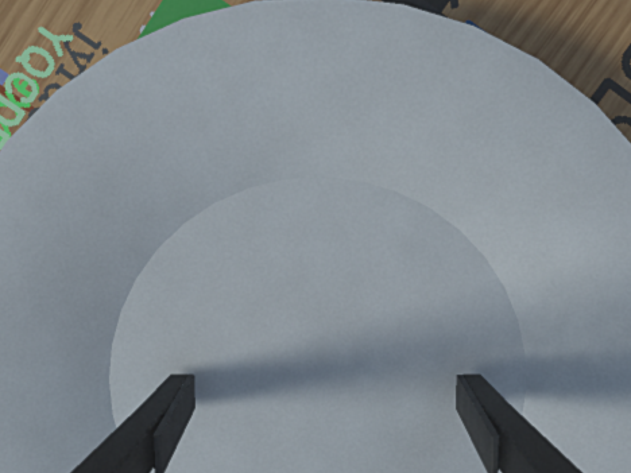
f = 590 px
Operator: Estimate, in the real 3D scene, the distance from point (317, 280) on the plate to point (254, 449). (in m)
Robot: The distance is about 0.048 meters.
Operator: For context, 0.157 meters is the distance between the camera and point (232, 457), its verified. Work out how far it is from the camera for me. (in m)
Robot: It's 0.157 meters, as stated.
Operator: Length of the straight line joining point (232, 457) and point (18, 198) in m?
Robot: 0.084 meters
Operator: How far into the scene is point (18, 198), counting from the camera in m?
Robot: 0.136 meters from the camera.
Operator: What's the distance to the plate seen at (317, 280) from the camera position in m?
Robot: 0.149 meters.
